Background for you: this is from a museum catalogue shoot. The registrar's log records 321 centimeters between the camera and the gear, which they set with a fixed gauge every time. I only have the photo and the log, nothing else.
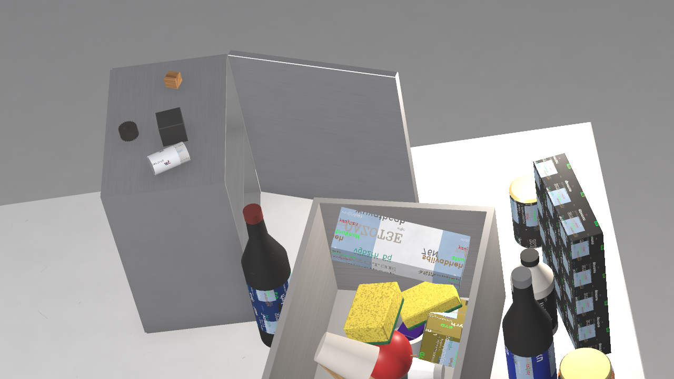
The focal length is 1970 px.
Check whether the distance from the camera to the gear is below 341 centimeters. Yep.
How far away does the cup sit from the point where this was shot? 301 centimeters.
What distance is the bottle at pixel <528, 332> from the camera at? 300 centimeters.
